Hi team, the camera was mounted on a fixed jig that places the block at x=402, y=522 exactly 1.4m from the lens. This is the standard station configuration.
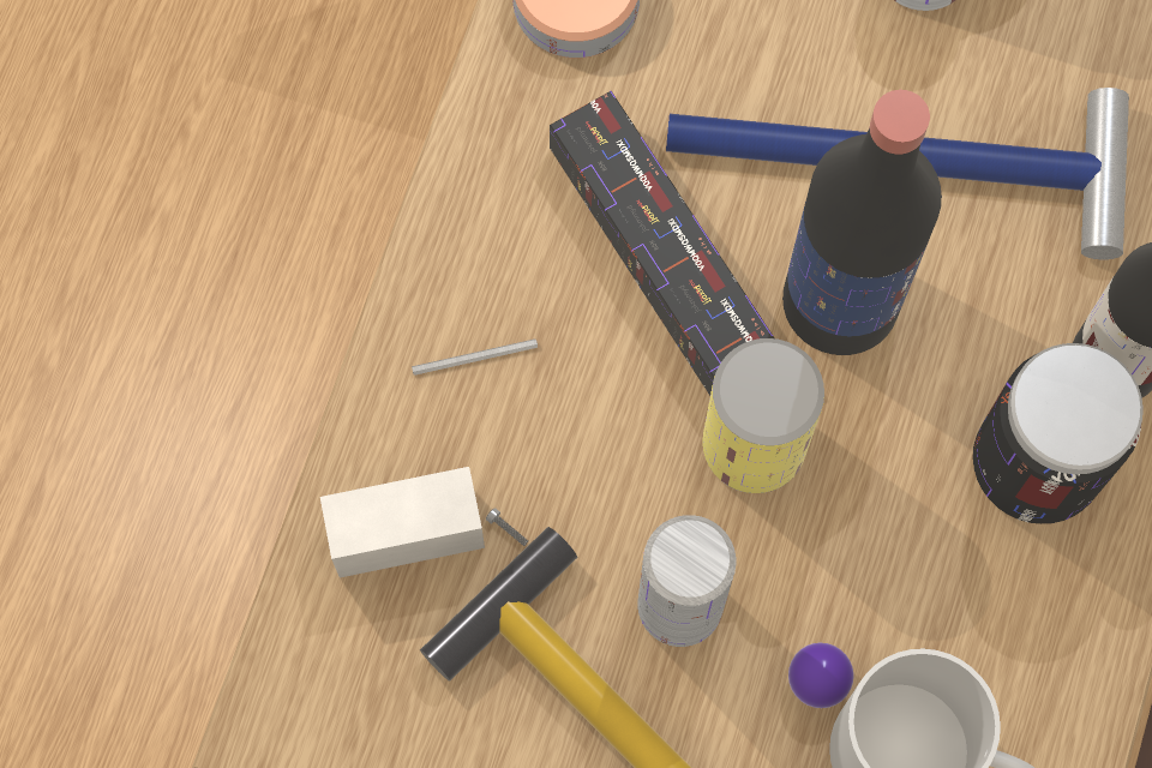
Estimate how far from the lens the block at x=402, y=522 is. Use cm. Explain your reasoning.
Distance = 140.0 cm, as given
Answer: 140.0 cm
